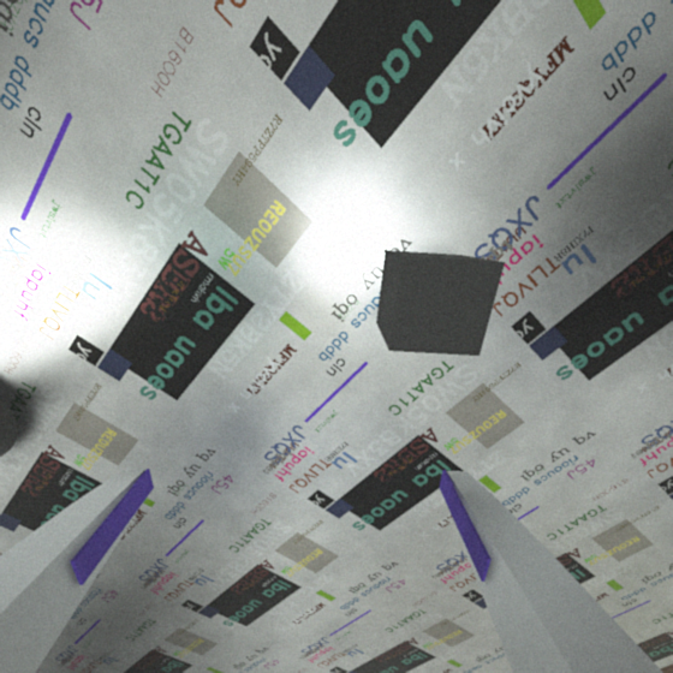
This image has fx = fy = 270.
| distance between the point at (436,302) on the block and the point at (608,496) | 11 in |
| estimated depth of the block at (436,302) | 5 in |
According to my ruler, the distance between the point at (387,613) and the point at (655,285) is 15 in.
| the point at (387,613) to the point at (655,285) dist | 15 in |
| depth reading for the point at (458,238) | 6 in |
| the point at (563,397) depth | 8 in |
